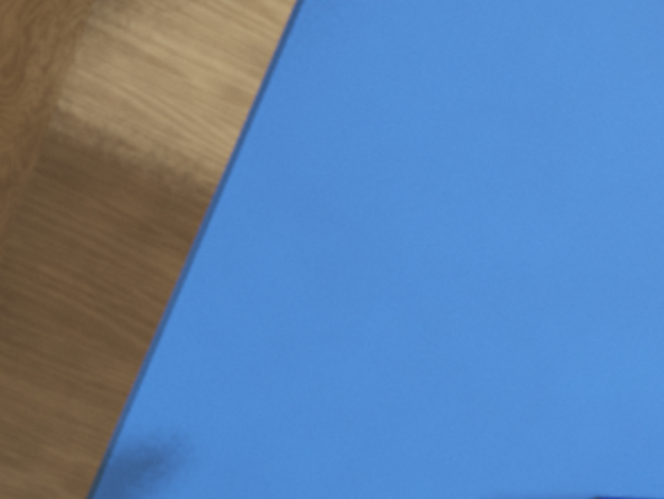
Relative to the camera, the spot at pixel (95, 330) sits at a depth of 1222 millimeters.
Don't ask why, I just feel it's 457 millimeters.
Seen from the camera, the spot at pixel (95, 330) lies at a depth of 1222 millimeters.
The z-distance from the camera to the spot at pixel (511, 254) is 257 millimeters.
